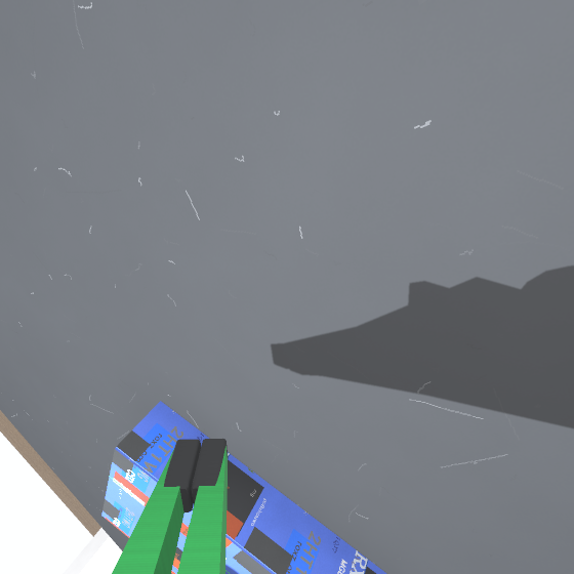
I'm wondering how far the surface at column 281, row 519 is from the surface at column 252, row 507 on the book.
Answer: 0.7 inches
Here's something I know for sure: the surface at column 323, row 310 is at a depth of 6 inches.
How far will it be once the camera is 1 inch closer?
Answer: 5 inches
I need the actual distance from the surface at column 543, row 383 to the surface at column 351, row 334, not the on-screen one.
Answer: 2.6 inches
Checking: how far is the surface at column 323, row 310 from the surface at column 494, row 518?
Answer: 4.7 inches
